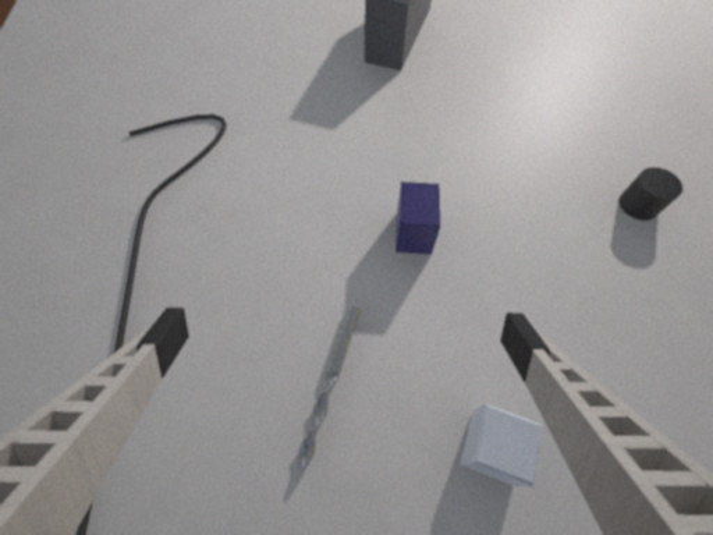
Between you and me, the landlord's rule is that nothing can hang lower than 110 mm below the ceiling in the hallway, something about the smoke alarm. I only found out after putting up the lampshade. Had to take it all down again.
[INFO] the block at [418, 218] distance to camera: 255 mm
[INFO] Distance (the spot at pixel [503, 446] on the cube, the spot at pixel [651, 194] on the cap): 207 mm
